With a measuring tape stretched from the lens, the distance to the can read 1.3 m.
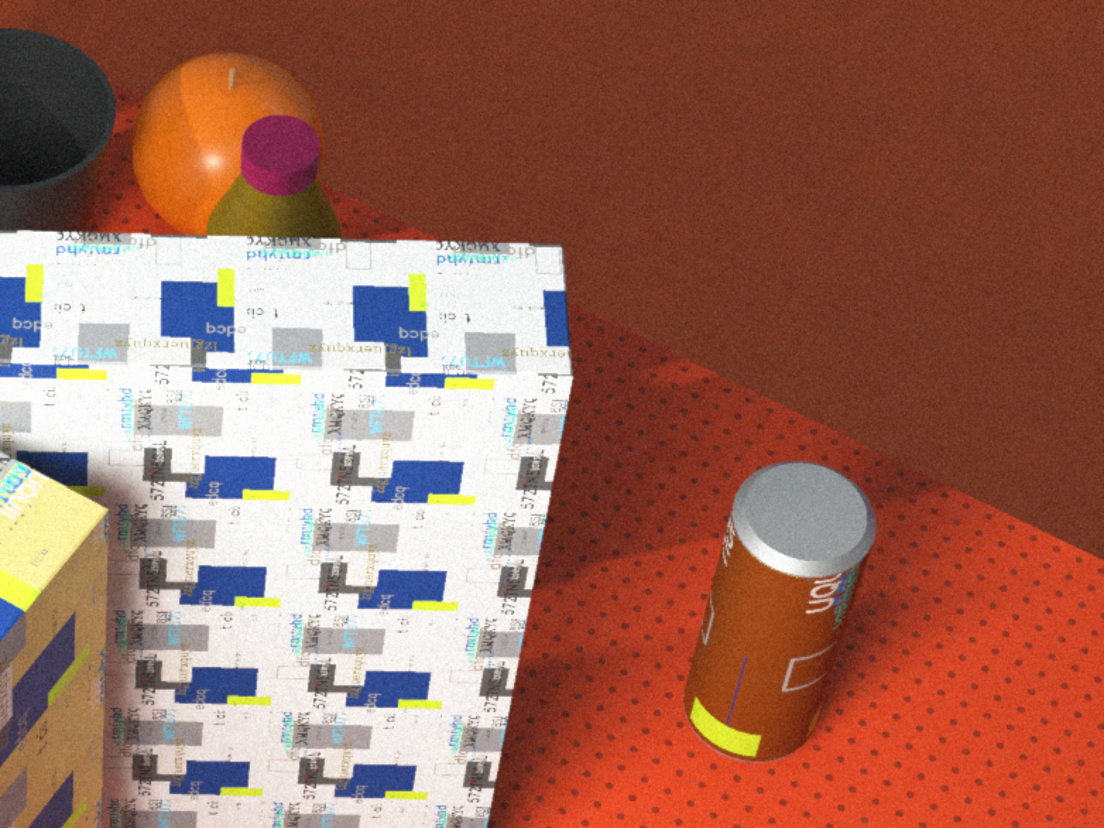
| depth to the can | 1.3 m |
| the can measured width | 0.05 m |
